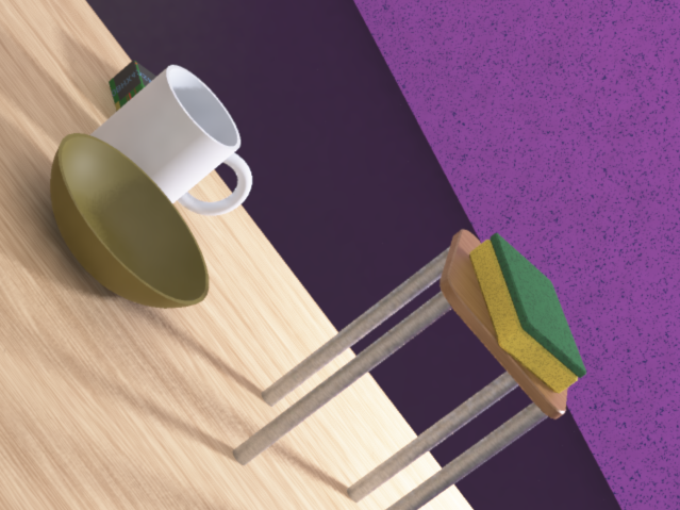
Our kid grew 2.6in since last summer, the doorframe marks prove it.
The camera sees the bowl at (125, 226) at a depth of 51.7in.
